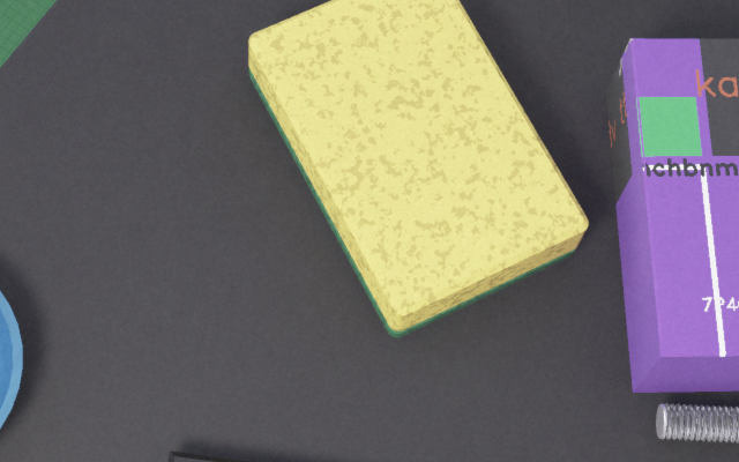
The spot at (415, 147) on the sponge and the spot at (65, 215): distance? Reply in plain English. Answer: 11.9 cm
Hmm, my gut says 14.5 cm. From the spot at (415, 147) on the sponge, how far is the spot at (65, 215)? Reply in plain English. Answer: Roughly 11.9 cm.
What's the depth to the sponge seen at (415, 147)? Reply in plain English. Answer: About 54.6 cm.
